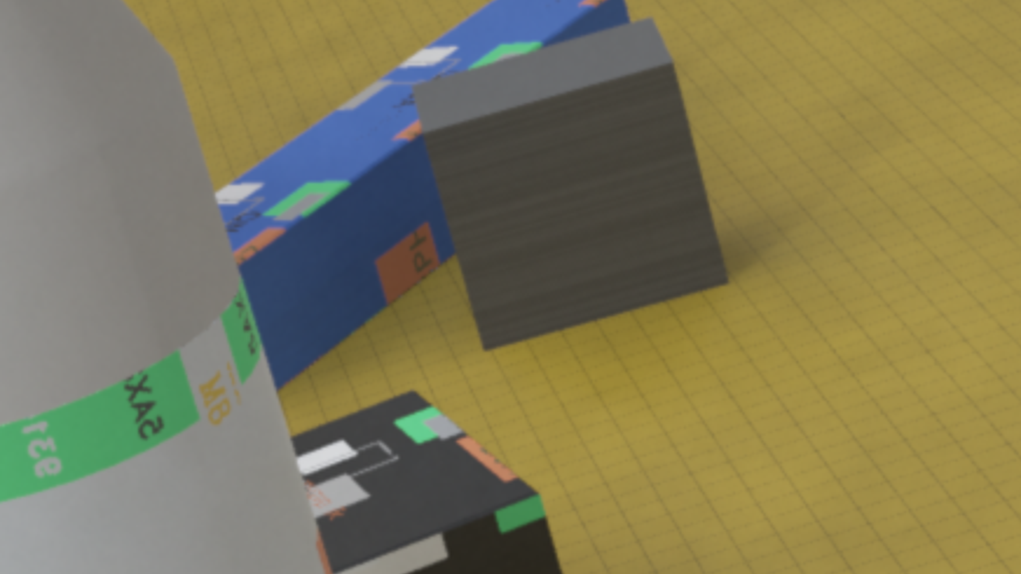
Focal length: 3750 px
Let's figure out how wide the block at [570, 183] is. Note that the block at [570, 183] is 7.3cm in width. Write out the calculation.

Actual size ≈ 7.3 cm, as given
So the width is 7.3 cm.
